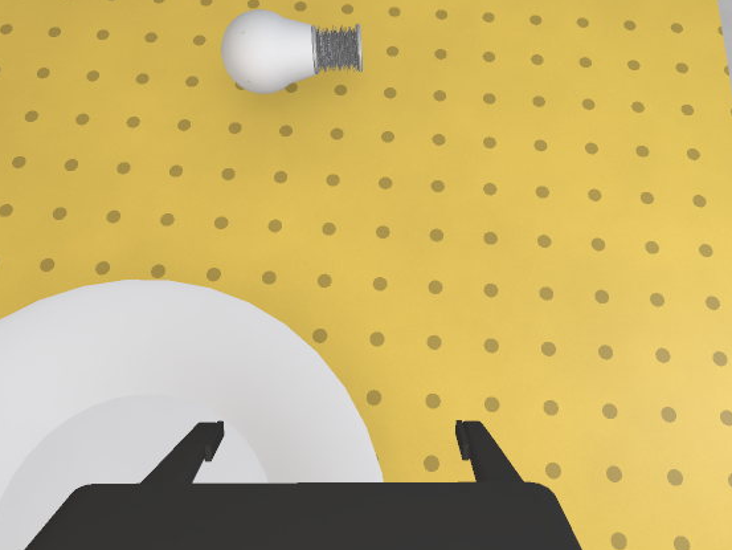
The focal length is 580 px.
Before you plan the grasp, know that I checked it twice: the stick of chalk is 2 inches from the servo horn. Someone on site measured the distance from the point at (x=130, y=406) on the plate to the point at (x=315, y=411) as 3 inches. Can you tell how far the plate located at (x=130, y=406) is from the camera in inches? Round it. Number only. 9
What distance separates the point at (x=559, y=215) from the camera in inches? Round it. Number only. 10
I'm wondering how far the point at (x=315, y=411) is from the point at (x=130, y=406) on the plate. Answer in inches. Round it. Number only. 3
